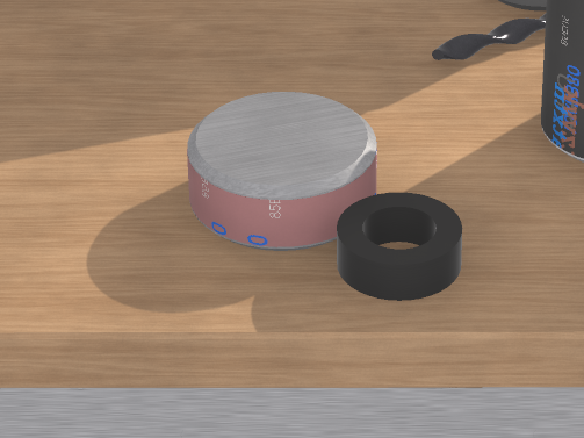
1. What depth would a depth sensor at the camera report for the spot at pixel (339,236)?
Around 986 millimetres
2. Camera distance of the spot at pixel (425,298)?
Around 981 millimetres
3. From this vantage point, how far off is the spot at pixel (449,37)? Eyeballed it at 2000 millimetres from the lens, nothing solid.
Around 1160 millimetres
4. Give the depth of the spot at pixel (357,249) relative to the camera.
Around 978 millimetres
